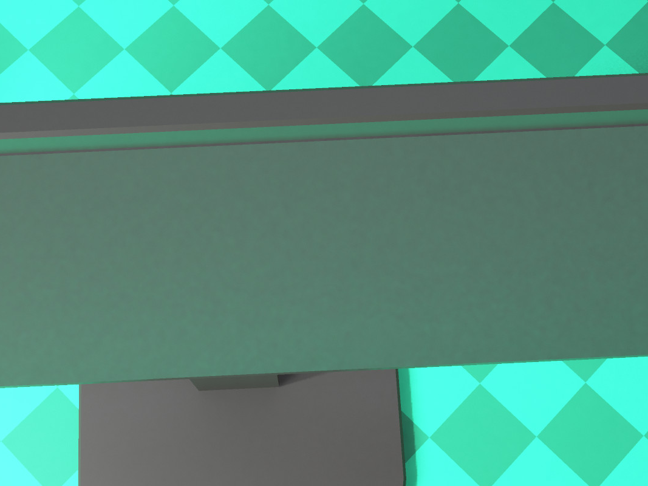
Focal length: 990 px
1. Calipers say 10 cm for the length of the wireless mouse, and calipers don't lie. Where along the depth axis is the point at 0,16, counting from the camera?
approximately 76.1 cm
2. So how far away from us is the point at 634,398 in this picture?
approximately 69.4 cm
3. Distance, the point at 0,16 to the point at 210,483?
approximately 39 cm
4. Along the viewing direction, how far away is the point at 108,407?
approximately 67.4 cm
